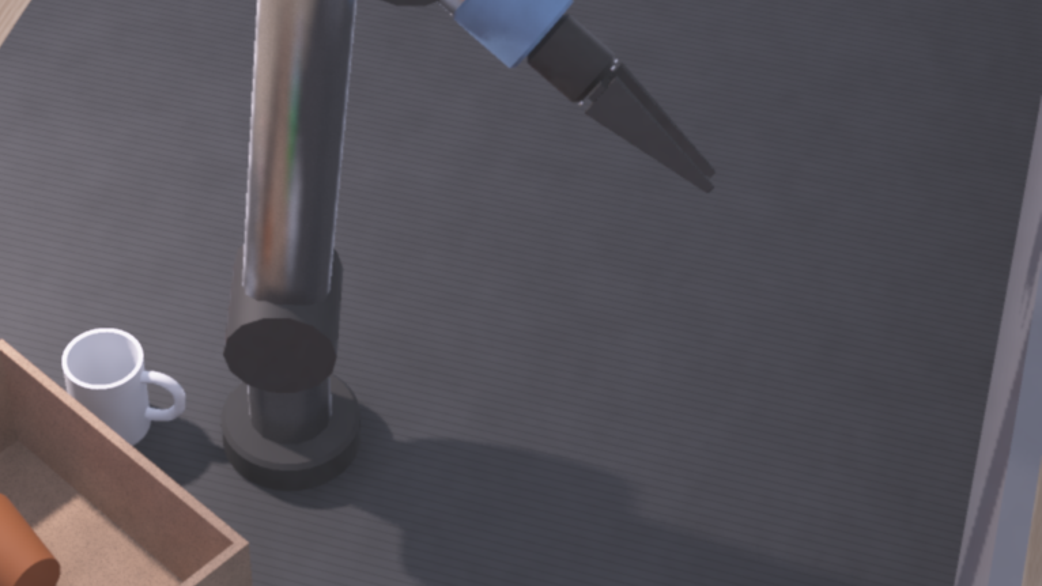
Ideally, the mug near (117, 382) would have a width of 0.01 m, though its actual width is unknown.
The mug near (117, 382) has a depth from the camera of 1.91 m.
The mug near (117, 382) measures 0.06 m across.
